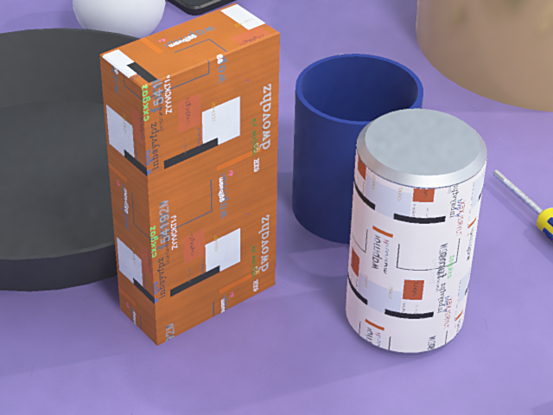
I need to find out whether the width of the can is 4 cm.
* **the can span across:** 6 cm
